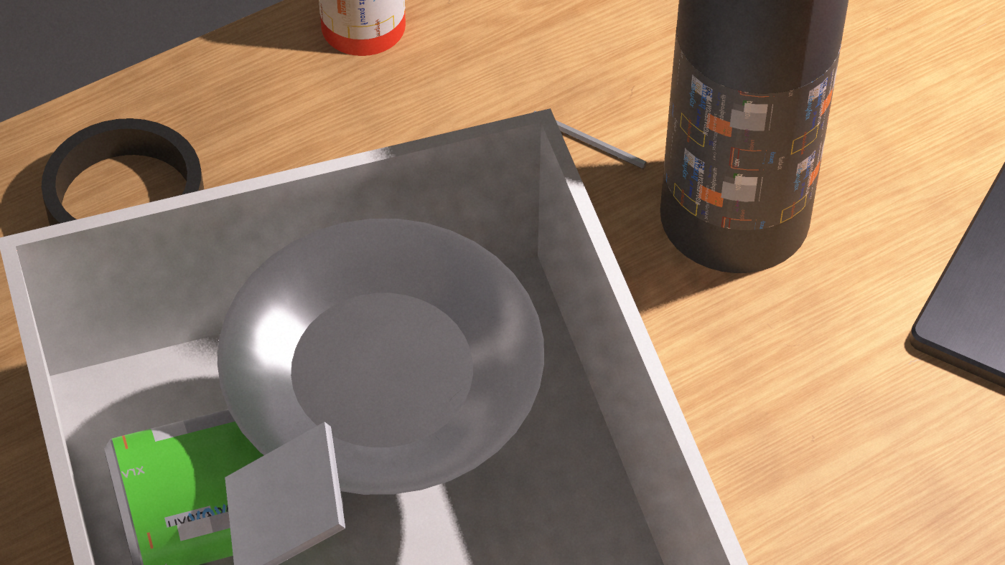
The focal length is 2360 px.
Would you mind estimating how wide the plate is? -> approximately 165 mm
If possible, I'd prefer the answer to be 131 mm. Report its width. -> approximately 165 mm
